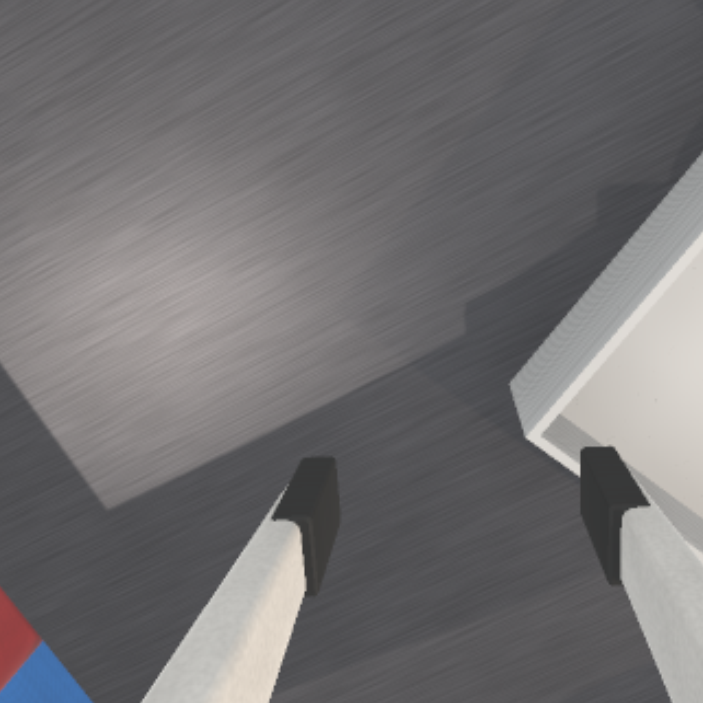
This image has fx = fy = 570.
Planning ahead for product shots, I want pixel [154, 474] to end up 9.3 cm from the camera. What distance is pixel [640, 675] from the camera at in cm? 19.6 cm from the camera.
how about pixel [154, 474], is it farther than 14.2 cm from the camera Yes
